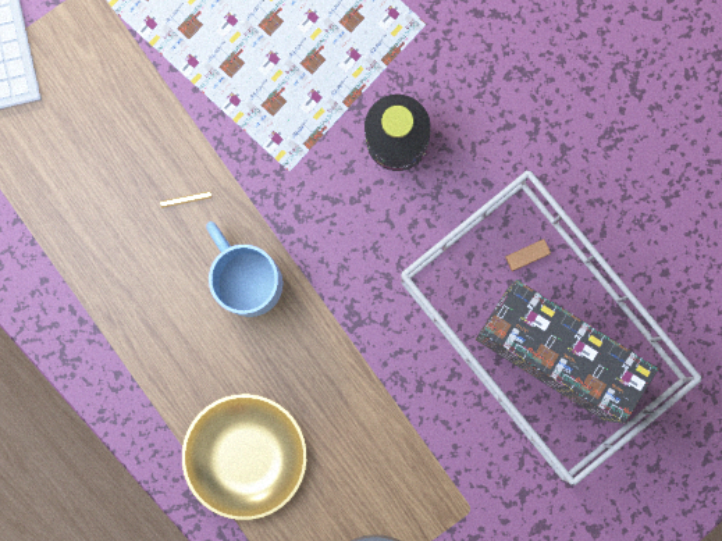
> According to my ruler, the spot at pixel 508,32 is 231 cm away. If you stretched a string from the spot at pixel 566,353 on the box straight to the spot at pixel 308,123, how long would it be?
42 cm
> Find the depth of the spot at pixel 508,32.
231 cm
